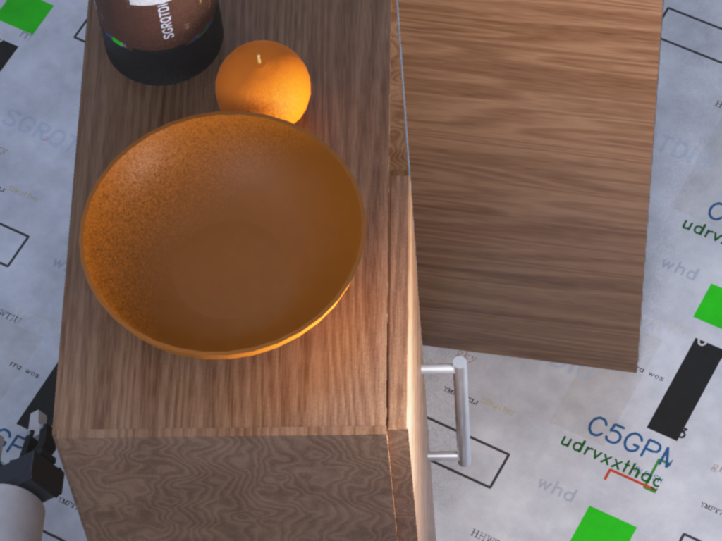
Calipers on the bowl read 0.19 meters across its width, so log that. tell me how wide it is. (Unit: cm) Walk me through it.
Physical size = 19.0 cm (as stated)
So the width is 19.0 cm.
